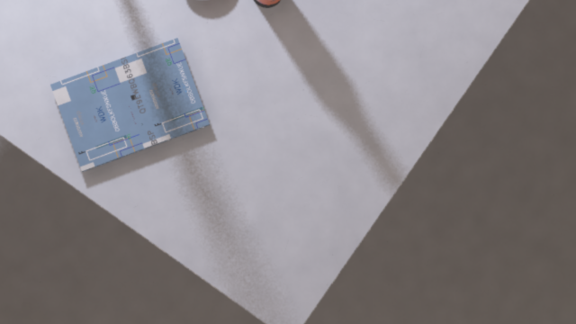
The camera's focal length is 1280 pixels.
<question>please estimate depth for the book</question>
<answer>2.35 m</answer>
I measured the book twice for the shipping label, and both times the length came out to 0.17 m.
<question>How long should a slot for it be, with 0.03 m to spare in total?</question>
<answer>0.2 m</answer>
